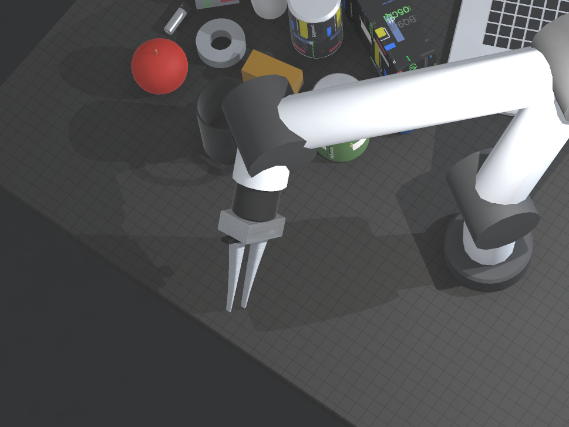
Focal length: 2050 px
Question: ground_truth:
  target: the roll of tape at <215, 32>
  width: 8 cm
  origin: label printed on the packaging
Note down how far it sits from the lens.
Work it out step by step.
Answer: Physical size = 8.0 cm (given)
Endpoints: (196, 47), (245, 39)
Apparent size = sqrt((245 - 196)^2 + (47 - 39)^2) = 50 px
Depth = focal length * physical size / apparent size = 2050 * 8.0 / 50 = 328.0 cm
